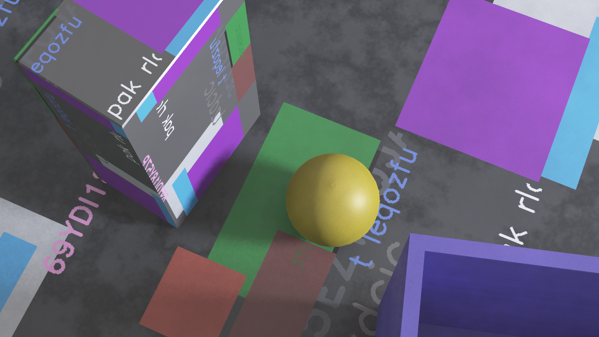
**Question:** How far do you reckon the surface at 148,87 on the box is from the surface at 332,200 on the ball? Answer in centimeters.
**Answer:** 14

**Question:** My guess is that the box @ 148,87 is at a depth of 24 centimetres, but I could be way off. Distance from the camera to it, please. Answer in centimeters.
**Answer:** 37

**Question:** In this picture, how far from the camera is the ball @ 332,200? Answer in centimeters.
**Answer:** 47

